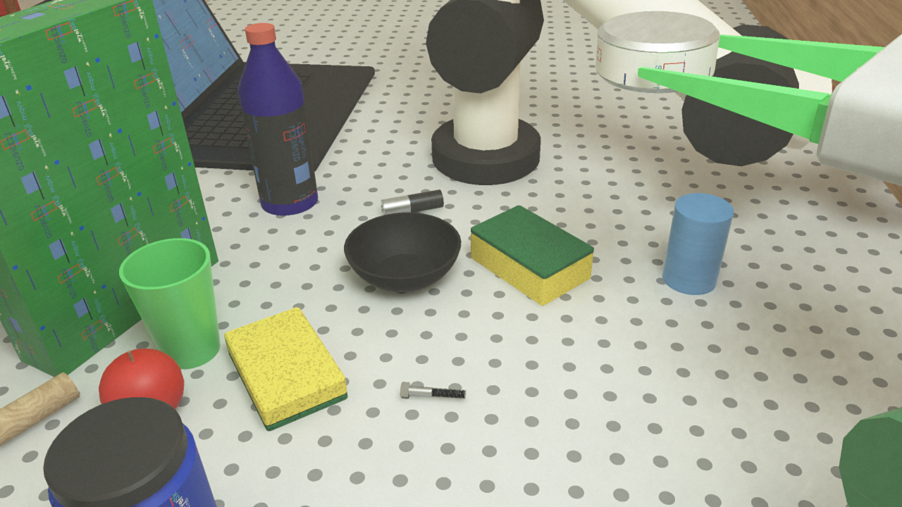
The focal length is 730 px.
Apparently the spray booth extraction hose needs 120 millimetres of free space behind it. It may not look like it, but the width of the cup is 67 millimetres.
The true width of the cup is 67 millimetres.
